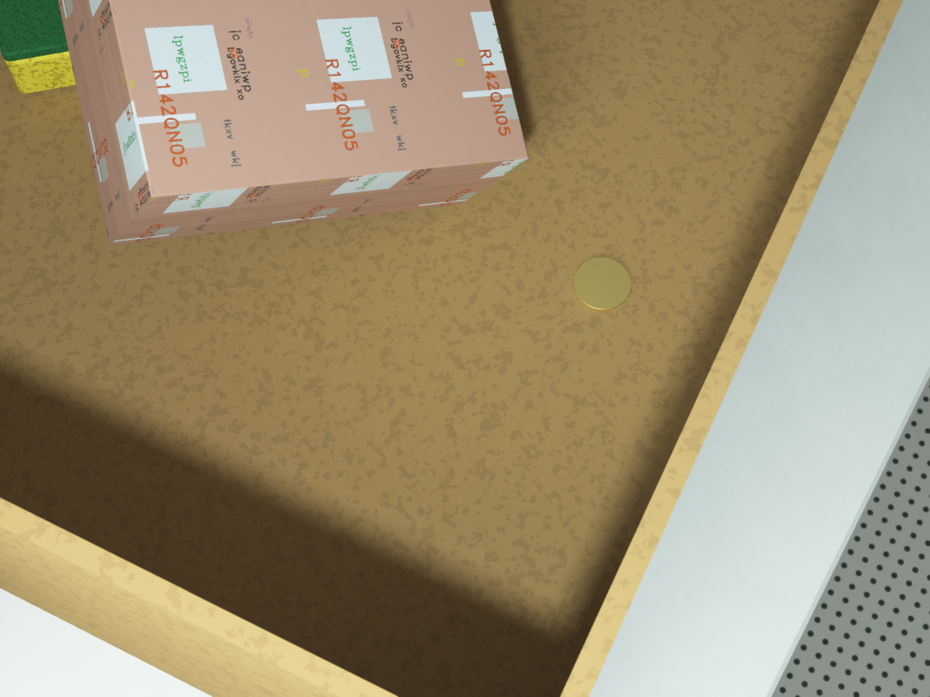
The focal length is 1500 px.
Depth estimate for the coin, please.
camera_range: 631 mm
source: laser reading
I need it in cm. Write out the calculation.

Depth ≈ 63.1 cm (your figure)
No estimate is needed, so the answer is 63.1 cm.
